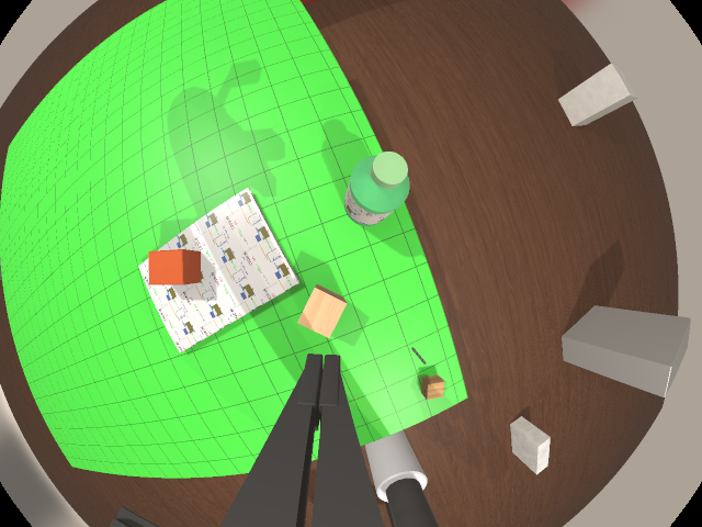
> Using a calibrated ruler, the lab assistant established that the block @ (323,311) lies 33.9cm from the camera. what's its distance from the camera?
No need to estimate: it's 33.9cm.
